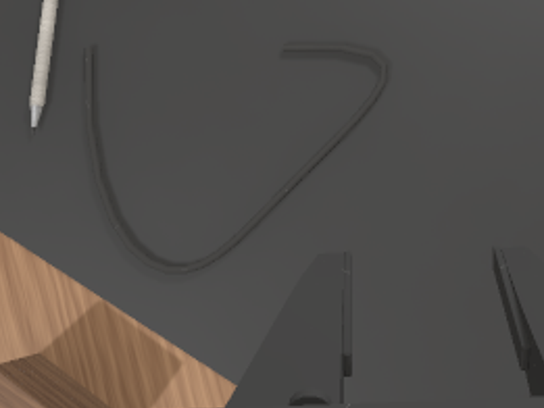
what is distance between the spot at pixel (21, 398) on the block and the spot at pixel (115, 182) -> About 12.1 centimeters
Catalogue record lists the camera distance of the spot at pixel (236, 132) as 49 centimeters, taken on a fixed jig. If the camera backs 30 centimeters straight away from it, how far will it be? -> 79 centimeters
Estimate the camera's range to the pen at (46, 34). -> About 50.6 centimeters
